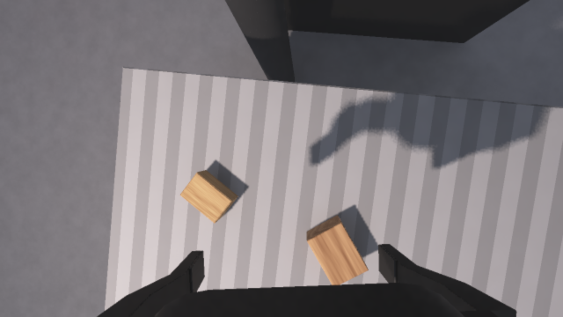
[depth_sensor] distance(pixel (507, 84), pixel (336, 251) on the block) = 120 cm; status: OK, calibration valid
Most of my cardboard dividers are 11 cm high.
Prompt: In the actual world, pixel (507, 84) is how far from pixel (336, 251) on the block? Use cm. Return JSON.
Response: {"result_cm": 120}

